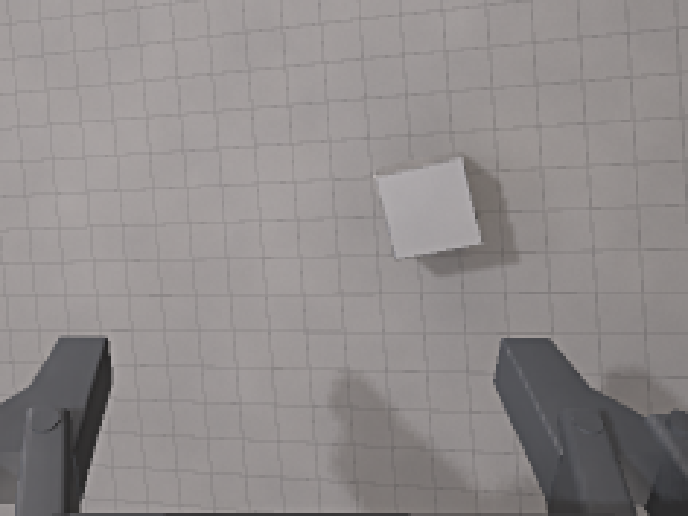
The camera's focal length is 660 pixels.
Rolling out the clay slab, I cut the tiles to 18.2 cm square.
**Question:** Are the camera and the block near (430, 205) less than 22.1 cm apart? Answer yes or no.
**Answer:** yes

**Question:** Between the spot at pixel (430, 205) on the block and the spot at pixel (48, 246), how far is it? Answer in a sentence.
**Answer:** Measured in 3D, the distance from the spot at pixel (430, 205) on the block to the spot at pixel (48, 246) is 13 cm.

